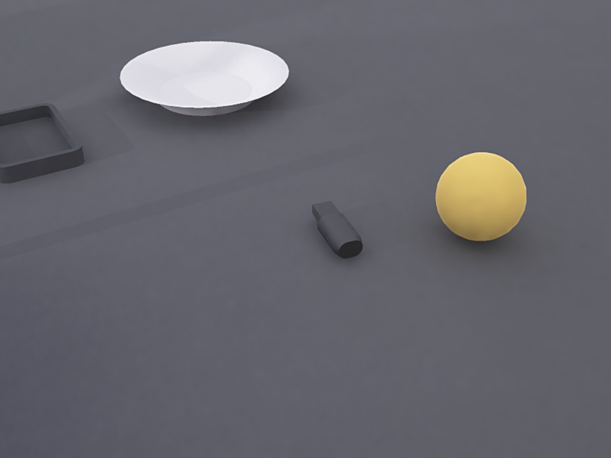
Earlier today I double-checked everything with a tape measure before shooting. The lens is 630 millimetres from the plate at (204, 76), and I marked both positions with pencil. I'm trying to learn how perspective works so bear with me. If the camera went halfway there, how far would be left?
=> 315 millimetres.
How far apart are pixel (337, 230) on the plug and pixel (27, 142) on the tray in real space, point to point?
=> Roughly 247 millimetres.
